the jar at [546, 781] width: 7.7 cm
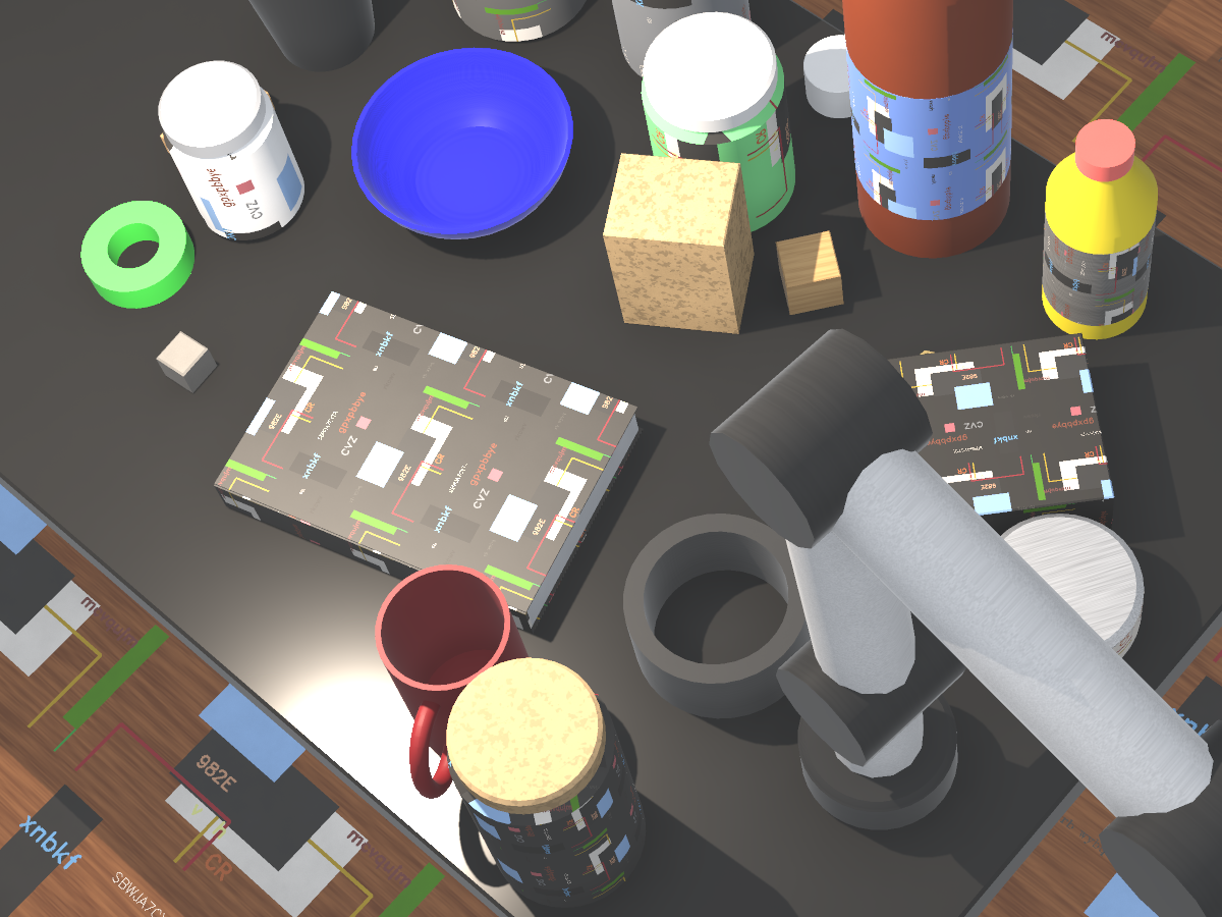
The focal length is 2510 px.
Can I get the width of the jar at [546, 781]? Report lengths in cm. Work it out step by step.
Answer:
True size = 7.7 cm (as stated)
There's nothing to calculate: the width is 7.7 cm.
